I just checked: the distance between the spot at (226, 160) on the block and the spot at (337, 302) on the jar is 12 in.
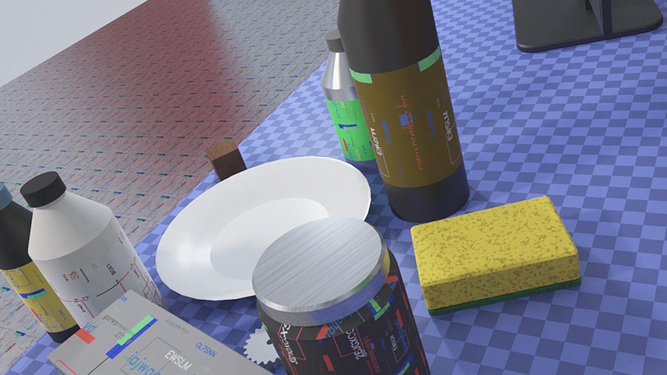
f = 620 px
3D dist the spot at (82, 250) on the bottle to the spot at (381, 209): 7.7 in
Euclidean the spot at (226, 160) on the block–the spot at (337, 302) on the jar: 12 in
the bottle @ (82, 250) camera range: 13.7 in
